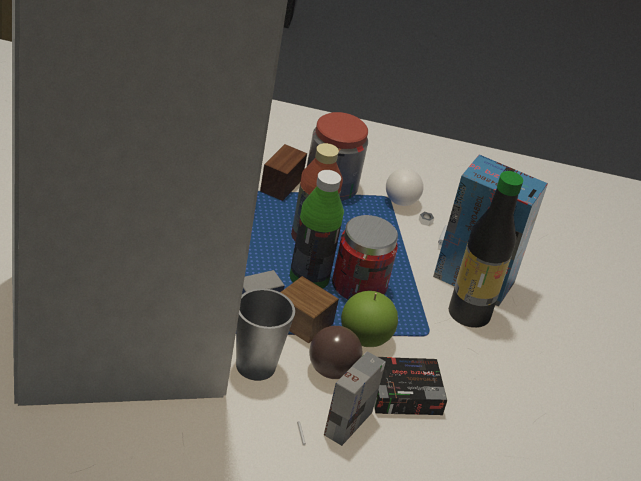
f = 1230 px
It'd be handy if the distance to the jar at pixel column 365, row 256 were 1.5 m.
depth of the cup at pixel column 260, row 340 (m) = 1.473
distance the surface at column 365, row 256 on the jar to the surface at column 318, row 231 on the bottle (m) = 0.069
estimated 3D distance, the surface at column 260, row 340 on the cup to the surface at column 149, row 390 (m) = 0.143
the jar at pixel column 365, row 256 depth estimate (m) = 1.612
